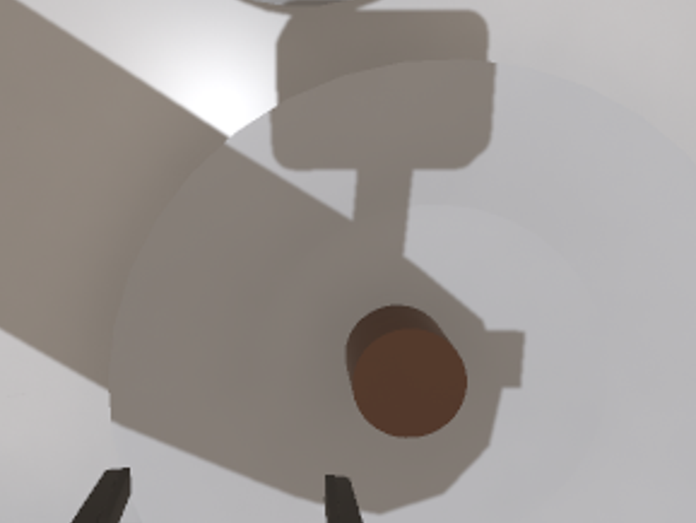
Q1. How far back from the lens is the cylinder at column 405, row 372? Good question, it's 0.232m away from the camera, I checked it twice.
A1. Based on your figure, 0.232m.

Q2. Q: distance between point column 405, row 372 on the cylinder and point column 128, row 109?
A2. It comes to 0.121m.

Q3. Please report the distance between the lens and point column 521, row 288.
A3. That's 0.259m.

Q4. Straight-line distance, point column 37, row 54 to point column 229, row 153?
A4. Straight line: 0.073m.

